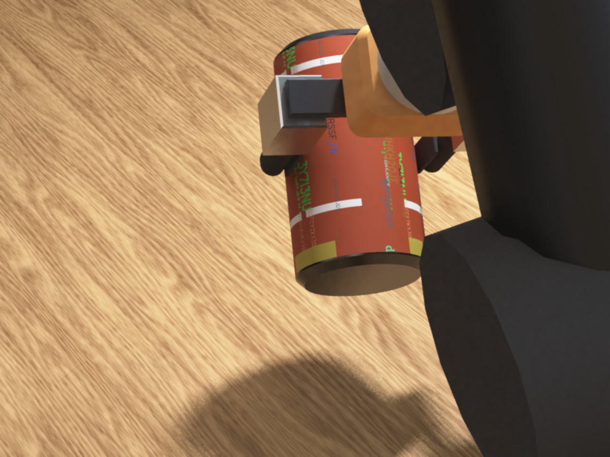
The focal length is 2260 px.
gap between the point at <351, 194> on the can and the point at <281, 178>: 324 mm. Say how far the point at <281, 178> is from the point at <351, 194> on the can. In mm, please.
324 mm
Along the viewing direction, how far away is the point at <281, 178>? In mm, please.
1414 mm
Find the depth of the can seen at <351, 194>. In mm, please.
1092 mm
